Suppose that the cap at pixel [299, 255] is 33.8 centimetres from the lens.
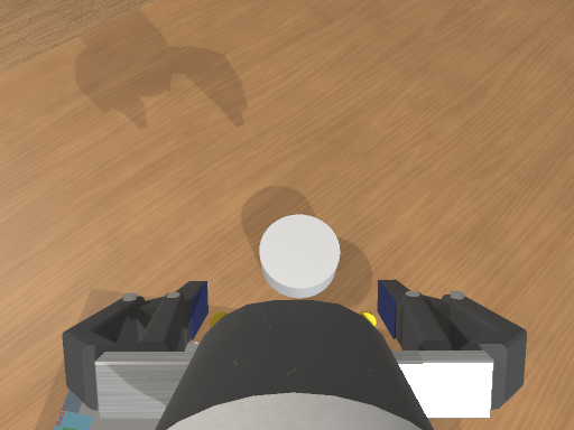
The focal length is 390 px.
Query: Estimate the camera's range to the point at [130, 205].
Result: about 39.5 centimetres
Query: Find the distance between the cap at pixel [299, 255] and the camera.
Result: 33.8 centimetres
